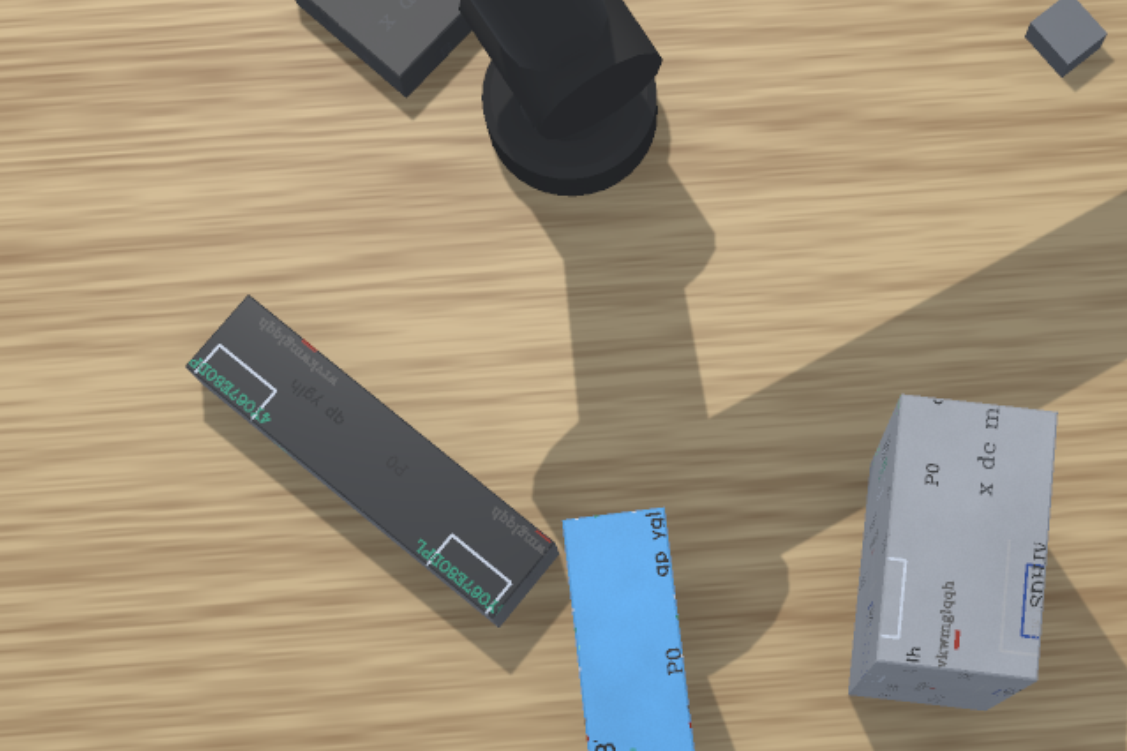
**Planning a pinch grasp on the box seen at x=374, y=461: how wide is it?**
Approx. 40 mm.

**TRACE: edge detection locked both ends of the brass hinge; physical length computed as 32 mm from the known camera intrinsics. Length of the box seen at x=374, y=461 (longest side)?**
Approx. 173 mm.

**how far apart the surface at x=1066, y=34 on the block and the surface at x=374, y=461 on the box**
Approx. 361 mm.

